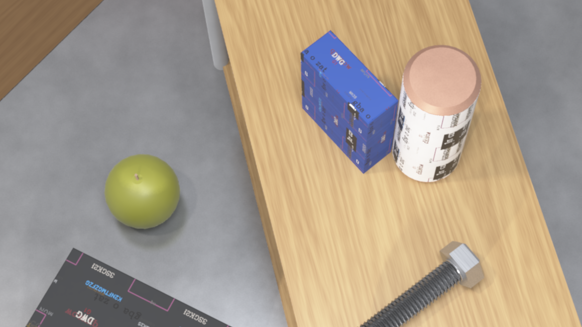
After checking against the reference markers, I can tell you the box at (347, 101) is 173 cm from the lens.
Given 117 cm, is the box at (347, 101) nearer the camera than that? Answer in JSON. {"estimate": false}
